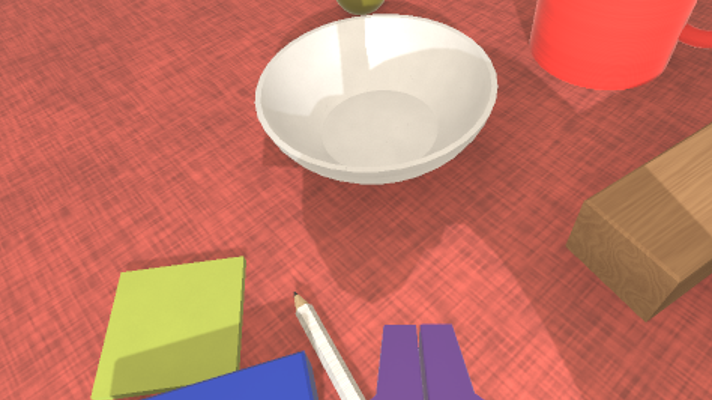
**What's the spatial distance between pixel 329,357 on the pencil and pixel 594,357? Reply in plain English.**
The distance is about 107 millimeters.

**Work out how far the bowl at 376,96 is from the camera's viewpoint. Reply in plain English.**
I'd say 302 millimeters.

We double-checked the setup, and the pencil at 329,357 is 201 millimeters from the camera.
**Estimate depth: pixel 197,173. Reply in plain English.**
284 millimeters from the camera.

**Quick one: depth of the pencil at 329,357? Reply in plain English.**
201 millimeters.

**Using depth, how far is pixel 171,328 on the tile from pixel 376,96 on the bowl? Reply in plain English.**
It comes to 171 millimeters.

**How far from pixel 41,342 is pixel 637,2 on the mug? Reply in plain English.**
329 millimeters

